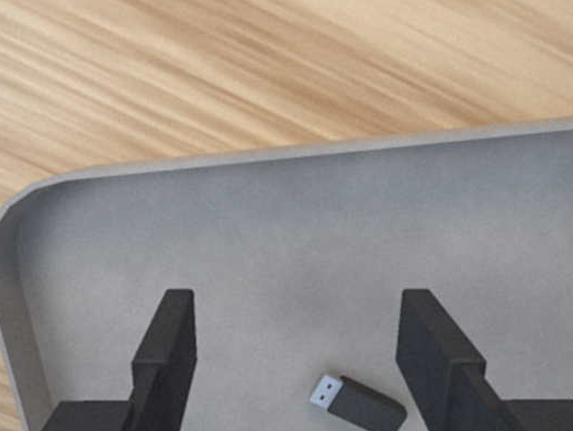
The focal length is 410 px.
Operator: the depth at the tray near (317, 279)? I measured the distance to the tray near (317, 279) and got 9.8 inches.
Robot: 9.8 inches from the camera.
